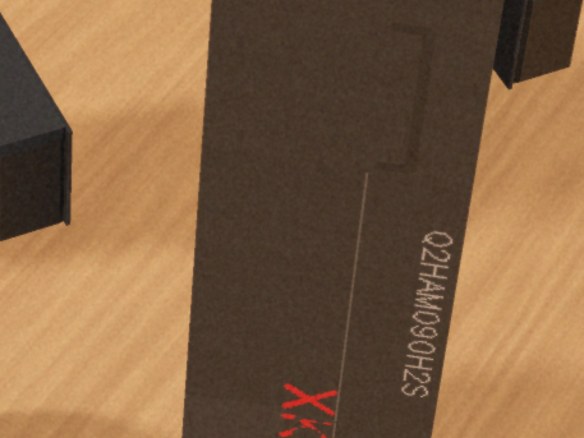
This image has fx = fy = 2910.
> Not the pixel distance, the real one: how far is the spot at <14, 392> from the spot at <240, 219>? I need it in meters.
around 0.581 m
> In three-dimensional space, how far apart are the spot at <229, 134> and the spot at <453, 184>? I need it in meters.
around 0.032 m
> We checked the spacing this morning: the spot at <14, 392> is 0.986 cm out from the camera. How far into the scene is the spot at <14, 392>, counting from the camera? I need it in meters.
That 0.986 cm doesn't fit this picture. I'd estimate 0.986 m.
